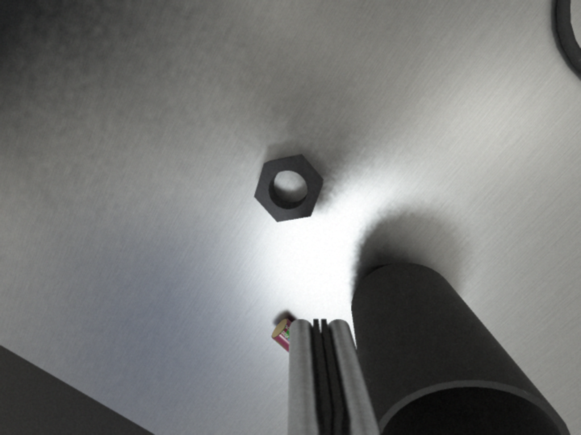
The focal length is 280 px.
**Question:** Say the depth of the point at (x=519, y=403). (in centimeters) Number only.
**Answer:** 13.5

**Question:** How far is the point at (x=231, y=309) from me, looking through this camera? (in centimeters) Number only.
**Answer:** 23

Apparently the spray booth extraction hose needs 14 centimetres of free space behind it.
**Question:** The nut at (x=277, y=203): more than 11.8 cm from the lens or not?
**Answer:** yep

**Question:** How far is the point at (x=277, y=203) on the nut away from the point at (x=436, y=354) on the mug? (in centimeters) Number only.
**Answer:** 11.7

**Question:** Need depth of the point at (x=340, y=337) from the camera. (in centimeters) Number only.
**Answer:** 10.2

